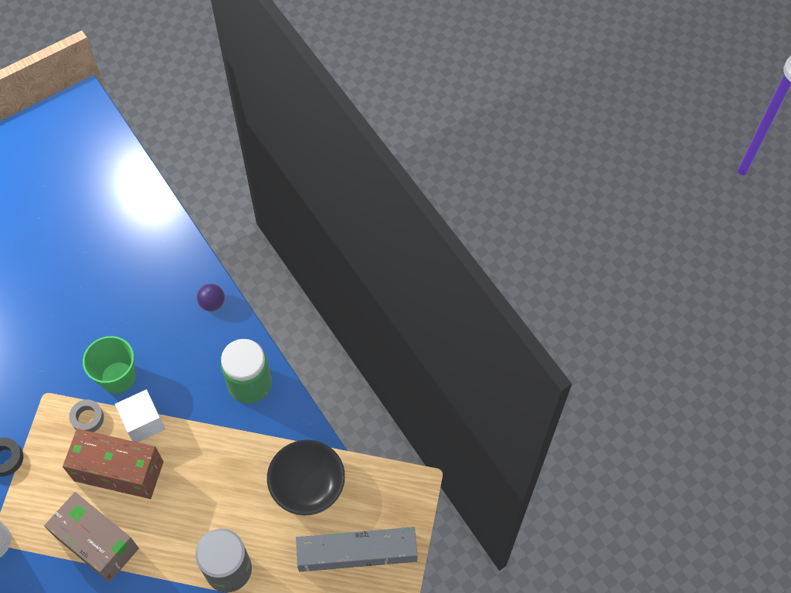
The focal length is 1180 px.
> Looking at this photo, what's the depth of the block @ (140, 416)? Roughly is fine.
192 centimetres.
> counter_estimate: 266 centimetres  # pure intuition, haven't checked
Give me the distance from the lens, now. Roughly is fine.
192 centimetres.
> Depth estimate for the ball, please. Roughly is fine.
203 centimetres.
